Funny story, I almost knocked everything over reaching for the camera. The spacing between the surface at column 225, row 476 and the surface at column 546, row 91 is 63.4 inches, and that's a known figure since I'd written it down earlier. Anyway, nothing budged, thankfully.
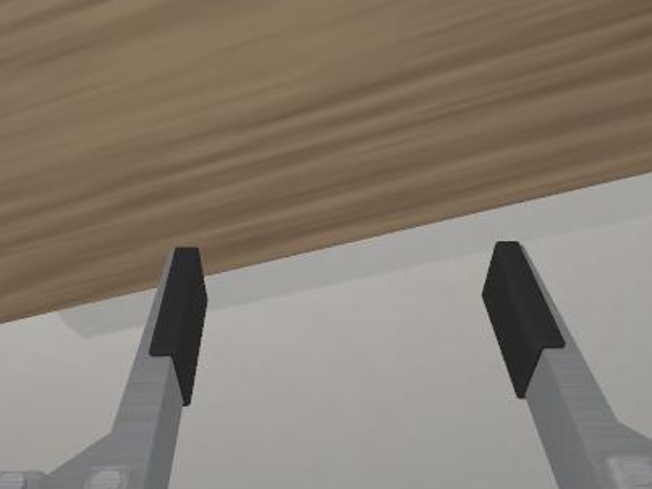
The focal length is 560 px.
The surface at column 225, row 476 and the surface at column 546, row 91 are 63.4 inches apart.
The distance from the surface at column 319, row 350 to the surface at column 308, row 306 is 5.4 inches.
